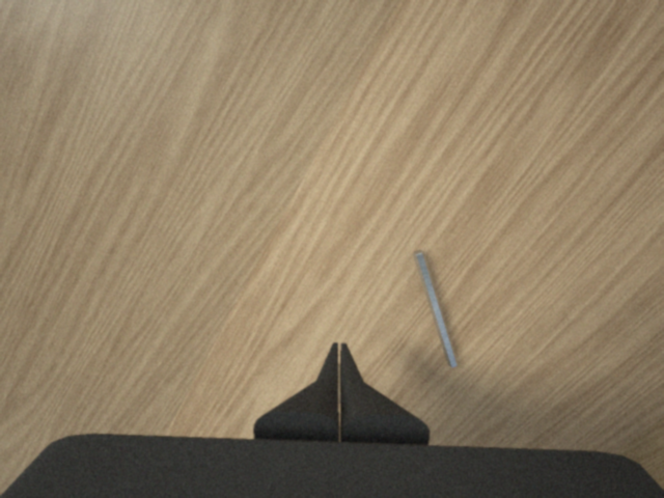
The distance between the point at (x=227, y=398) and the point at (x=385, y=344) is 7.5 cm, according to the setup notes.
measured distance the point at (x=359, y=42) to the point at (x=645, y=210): 11 cm
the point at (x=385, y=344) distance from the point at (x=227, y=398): 7.5 cm
